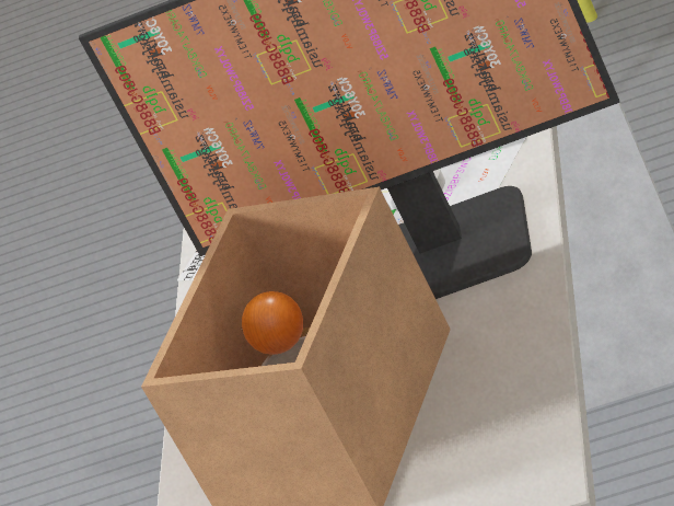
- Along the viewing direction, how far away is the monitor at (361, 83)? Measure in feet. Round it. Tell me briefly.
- Roughly 10 ft from the viewpoint.
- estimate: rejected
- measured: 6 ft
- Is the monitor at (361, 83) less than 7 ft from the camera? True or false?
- true
